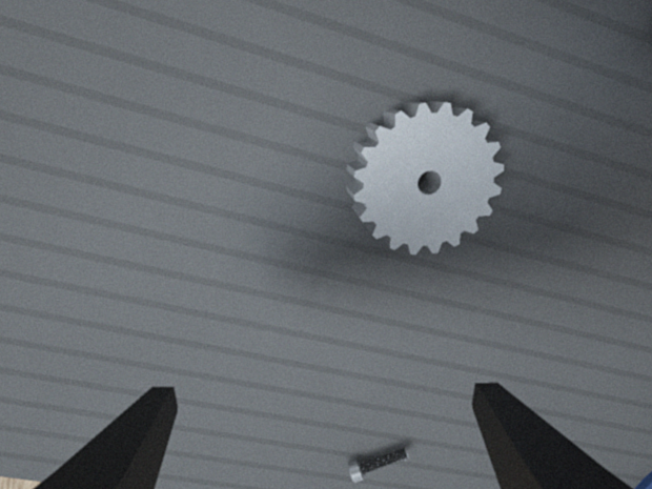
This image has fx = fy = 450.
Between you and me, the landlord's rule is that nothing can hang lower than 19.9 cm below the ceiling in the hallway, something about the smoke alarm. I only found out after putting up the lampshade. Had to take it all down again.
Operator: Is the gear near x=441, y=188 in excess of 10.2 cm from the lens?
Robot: Yes
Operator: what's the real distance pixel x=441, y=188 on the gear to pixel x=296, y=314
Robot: Roughly 7.6 cm in a straight line.
